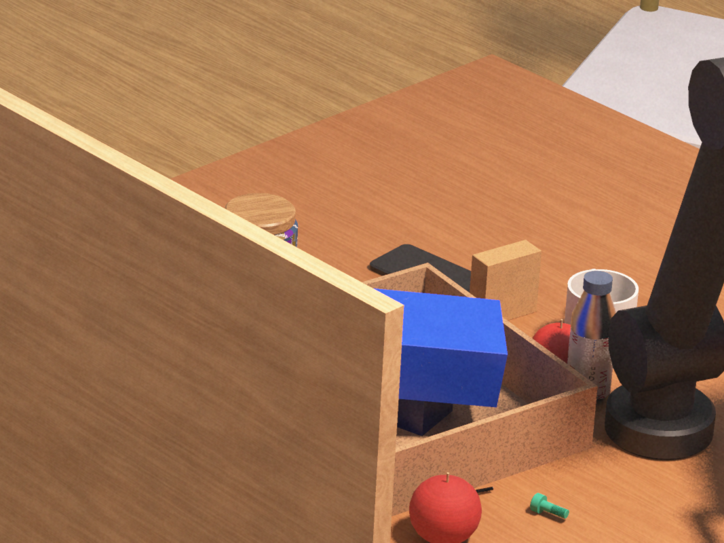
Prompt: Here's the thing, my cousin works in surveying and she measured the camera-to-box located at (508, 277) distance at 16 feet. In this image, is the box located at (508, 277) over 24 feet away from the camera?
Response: No.

